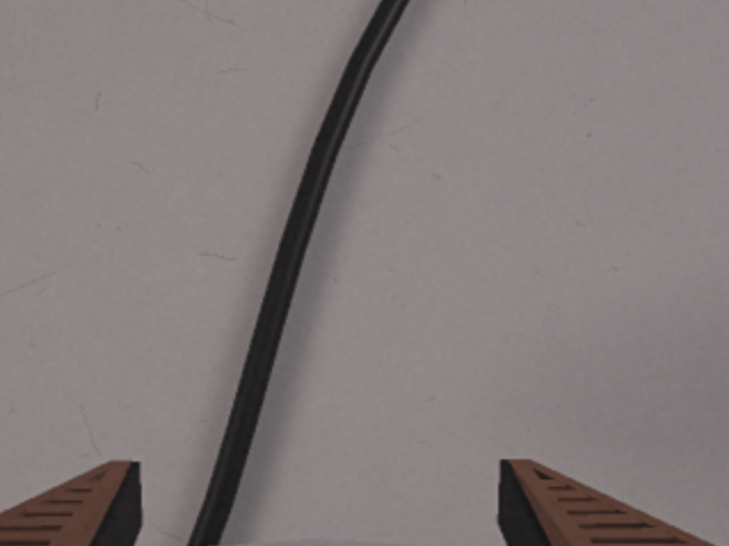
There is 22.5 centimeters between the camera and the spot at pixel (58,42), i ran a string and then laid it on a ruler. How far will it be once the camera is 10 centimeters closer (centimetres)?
12.5 centimeters

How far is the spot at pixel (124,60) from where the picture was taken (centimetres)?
22.6 centimeters

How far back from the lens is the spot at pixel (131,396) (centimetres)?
20.8 centimeters

